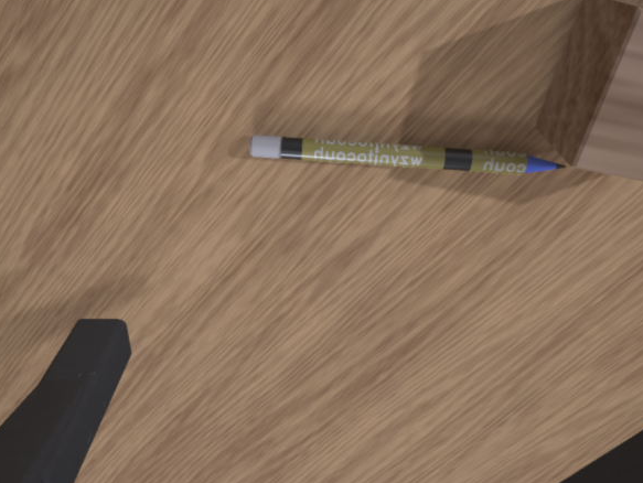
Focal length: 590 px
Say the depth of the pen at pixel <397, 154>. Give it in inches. 8.4in
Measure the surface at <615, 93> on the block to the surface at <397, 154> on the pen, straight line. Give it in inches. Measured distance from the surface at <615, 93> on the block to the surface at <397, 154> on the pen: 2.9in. 2.9in
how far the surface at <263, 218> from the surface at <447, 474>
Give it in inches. 6.6in
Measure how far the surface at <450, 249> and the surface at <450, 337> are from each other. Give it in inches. 1.7in
